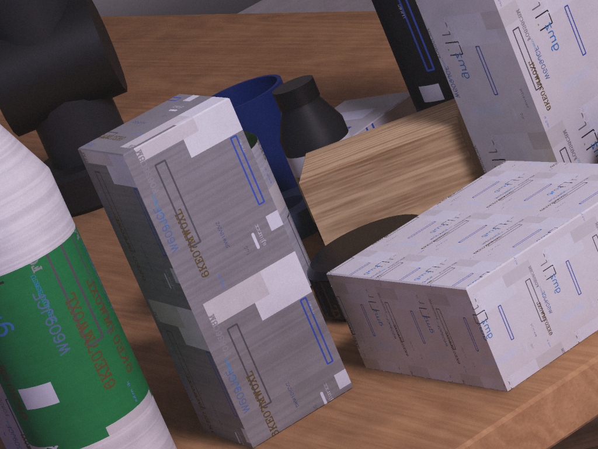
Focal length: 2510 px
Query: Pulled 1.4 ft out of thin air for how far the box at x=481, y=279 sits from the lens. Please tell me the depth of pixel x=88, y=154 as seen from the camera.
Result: Roughly 4.6 ft
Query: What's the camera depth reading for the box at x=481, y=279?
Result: Roughly 4.4 ft
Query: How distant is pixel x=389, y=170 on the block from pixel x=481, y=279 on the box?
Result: Roughly 1 ft
